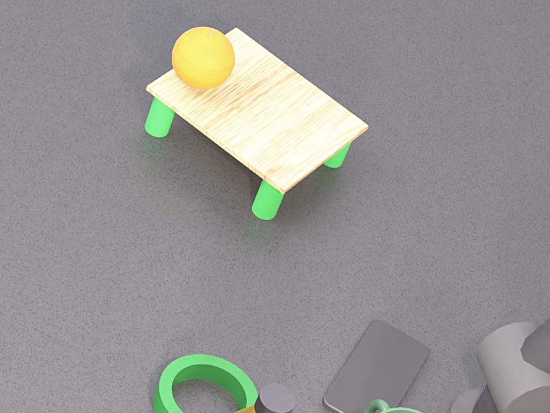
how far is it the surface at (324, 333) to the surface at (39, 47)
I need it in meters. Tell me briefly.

Somewhere around 0.48 m.

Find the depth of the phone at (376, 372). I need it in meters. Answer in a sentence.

That's 2.14 m.

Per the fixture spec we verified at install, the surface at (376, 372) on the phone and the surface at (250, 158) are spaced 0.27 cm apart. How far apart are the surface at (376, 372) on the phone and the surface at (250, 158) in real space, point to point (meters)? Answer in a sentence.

Roughly 0.27 m. The 0.27 cm figure must have the wrong number or unit.

